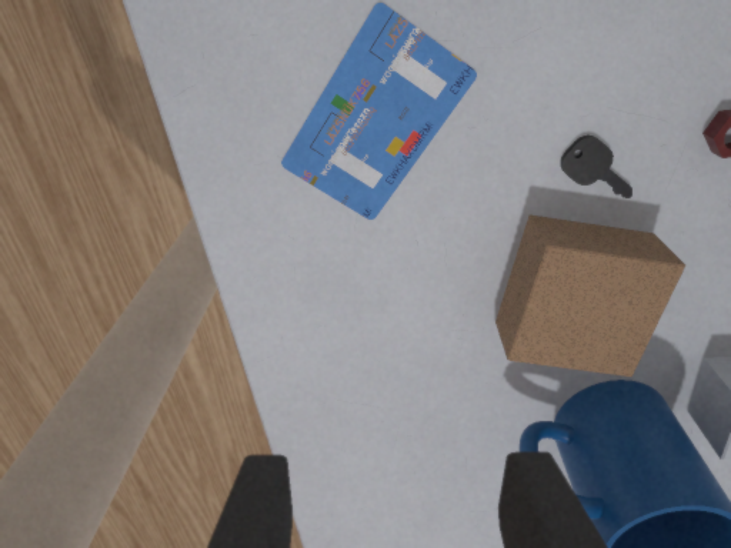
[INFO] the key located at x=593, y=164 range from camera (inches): 10.4
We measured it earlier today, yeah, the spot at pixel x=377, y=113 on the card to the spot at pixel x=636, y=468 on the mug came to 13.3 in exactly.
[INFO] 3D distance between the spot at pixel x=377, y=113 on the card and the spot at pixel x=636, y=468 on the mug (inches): 13.3
